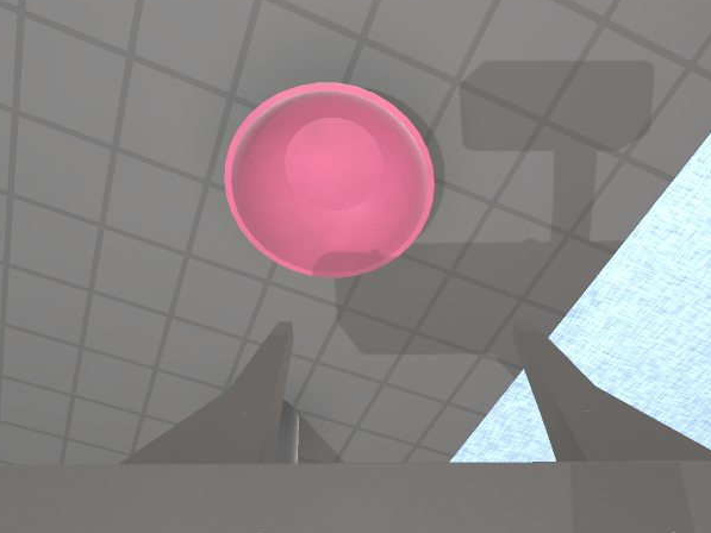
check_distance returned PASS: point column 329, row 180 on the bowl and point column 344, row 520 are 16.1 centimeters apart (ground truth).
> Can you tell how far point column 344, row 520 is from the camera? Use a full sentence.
The distance between the lens and point column 344, row 520 is 5.7 centimeters.
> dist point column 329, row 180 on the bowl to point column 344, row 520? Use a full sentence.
Going straight from point column 329, row 180 on the bowl to point column 344, row 520 covers 16.1 centimeters.
